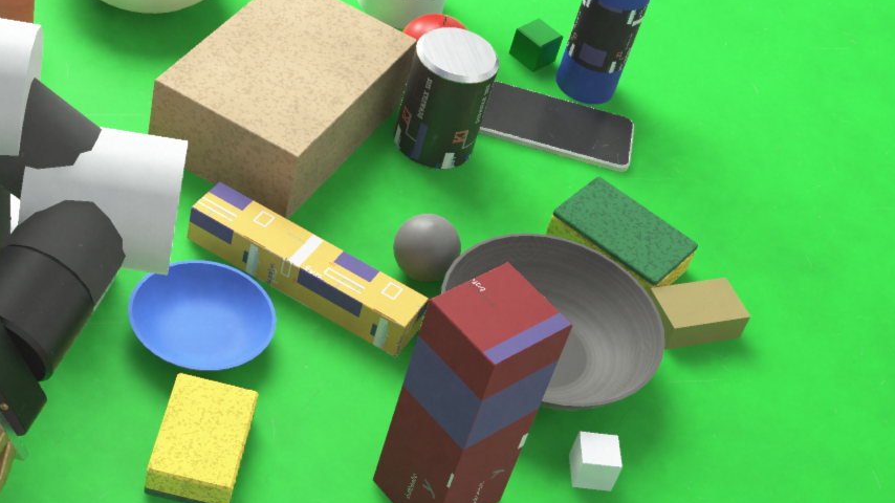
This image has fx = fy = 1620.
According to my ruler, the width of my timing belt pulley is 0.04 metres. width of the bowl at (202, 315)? Around 0.11 metres
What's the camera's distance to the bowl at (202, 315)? Around 1.28 metres
